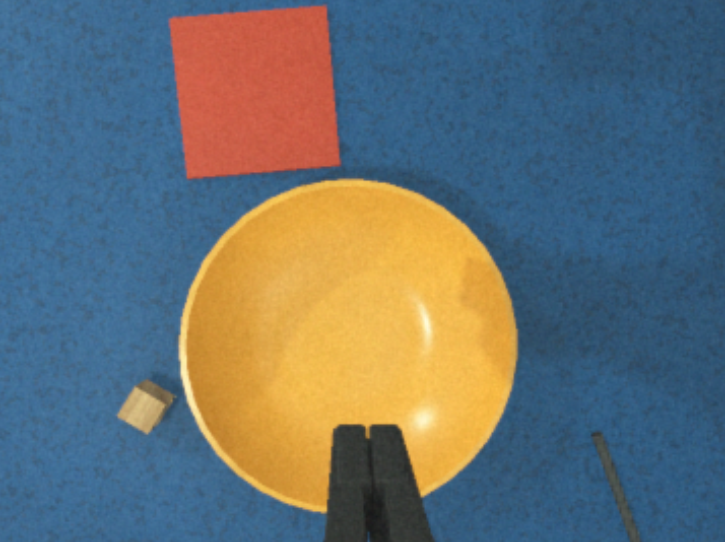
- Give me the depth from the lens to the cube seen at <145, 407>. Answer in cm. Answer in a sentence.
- The cube seen at <145, 407> sits 24.5 cm from the camera.
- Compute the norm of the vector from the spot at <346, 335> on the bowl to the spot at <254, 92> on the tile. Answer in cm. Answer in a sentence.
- In the real scene, the spot at <346, 335> on the bowl and the spot at <254, 92> on the tile are separated by 13.7 cm, point to point.
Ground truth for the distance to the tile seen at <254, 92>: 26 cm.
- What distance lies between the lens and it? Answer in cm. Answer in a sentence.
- Measured from the camera, the tile seen at <254, 92> is 26 cm away.
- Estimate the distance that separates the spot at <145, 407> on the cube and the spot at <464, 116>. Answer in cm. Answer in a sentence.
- The distance from the spot at <145, 407> on the cube to the spot at <464, 116> is 22 cm.
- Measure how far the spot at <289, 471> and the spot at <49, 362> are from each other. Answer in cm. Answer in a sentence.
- The straight-line distance between the spot at <289, 471> and the spot at <49, 362> is 13.9 cm.
